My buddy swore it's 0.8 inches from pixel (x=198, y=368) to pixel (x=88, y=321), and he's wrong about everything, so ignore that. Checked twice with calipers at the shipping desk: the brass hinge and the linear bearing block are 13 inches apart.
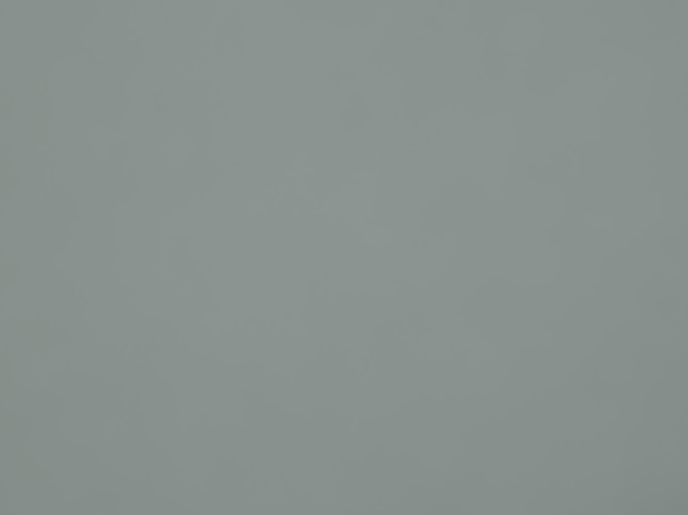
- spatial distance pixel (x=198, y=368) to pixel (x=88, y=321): 0.9 inches
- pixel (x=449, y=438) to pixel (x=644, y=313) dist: 1.8 inches
